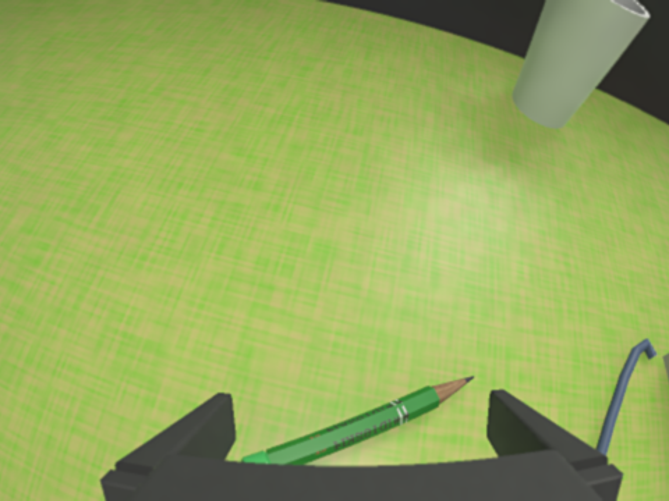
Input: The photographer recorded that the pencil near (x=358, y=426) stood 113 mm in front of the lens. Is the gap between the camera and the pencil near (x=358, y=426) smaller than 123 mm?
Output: yes
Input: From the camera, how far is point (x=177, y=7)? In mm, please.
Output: approx. 242 mm
